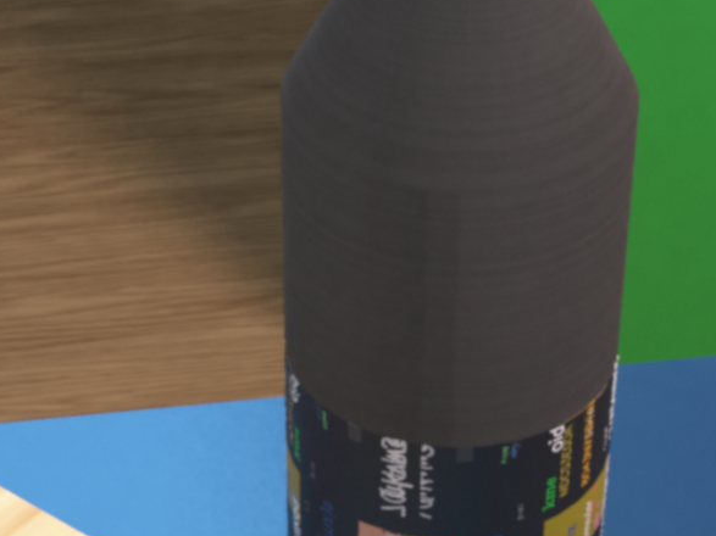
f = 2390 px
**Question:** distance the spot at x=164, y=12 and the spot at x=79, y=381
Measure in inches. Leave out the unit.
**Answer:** 25

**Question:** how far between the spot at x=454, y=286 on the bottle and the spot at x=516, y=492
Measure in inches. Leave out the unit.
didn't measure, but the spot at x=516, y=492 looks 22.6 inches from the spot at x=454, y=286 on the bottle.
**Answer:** 2.8

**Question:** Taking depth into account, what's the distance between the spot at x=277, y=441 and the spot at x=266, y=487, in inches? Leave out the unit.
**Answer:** 1

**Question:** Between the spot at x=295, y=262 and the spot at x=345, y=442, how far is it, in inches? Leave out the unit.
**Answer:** 1.9

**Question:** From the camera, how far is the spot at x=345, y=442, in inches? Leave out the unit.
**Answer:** 24

